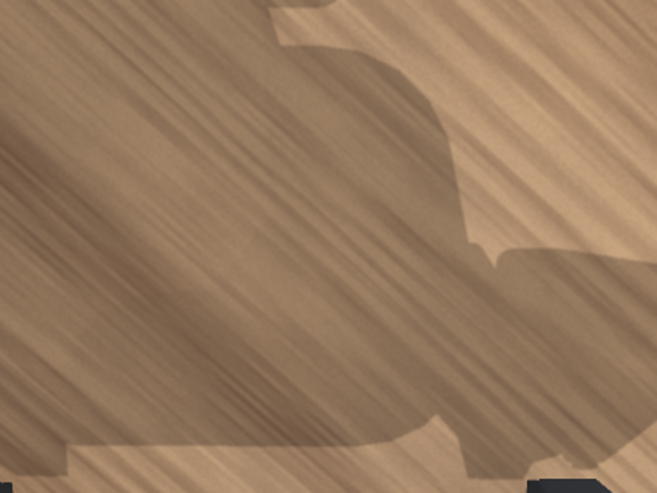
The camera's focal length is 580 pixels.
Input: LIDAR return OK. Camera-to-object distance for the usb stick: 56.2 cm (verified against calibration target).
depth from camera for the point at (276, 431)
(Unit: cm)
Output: It's roughly 11.2 centimeters from the lens.
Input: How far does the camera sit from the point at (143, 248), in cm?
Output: About 10.7 centimeters from the camera.
